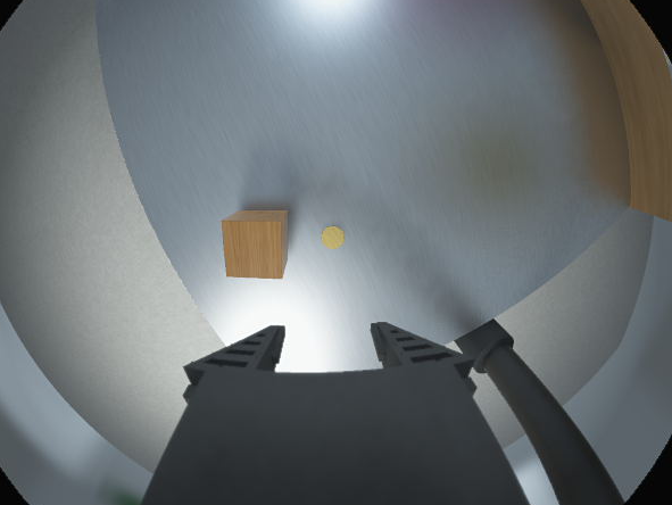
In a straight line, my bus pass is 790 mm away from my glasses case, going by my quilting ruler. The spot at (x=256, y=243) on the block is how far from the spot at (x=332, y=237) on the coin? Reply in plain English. Taking depth into account, the spot at (x=332, y=237) on the coin and the spot at (x=256, y=243) on the block are 89 mm apart.
